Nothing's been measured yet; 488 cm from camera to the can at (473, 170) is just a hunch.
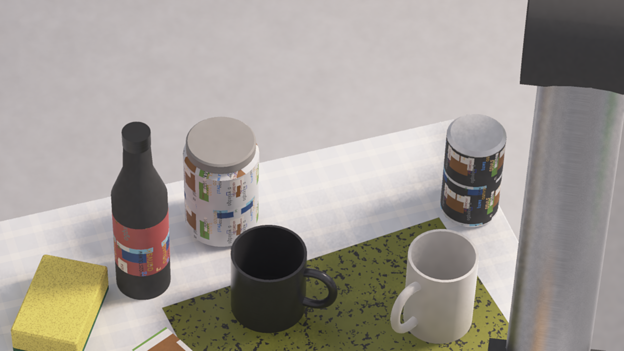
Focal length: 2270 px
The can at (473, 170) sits 248 cm from the camera.
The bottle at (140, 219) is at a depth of 238 cm.
